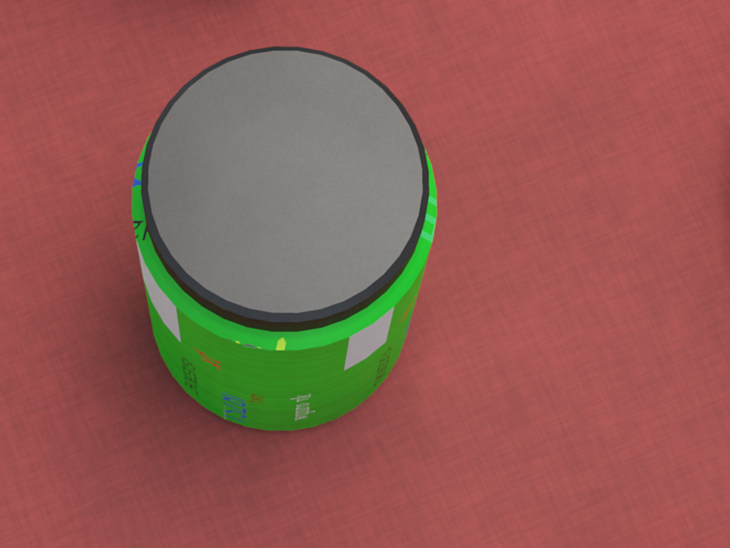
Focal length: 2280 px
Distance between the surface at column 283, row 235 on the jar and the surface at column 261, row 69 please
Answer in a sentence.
From the surface at column 283, row 235 on the jar to the surface at column 261, row 69 it is 4.6 centimetres.
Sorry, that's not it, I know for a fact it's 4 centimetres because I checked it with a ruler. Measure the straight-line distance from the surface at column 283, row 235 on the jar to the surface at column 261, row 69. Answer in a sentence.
The Euclidean distance from the surface at column 283, row 235 on the jar to the surface at column 261, row 69 measures 4 centimetres.
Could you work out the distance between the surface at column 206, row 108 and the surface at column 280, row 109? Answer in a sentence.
As the crow flies, the surface at column 206, row 108 to the surface at column 280, row 109 is 1.7 centimetres.
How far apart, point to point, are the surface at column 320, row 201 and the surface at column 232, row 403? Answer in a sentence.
As the crow flies, the surface at column 320, row 201 to the surface at column 232, row 403 is 9.7 centimetres.
